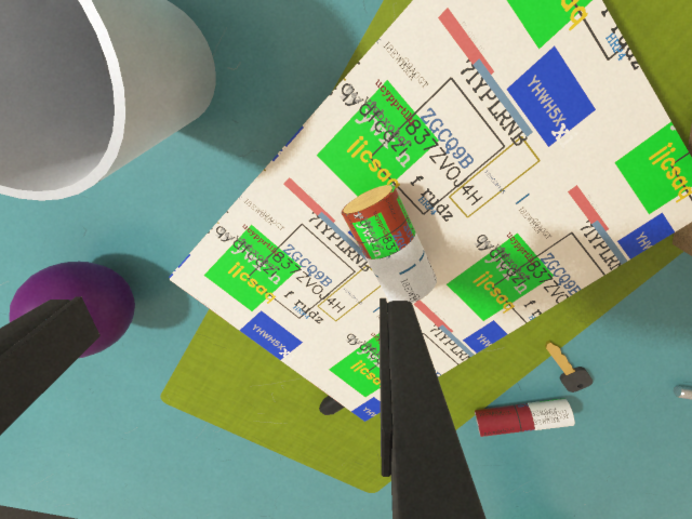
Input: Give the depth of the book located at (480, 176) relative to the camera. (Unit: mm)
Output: 156 mm
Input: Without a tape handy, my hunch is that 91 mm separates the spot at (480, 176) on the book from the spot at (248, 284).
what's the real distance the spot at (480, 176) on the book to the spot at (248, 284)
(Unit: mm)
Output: 131 mm
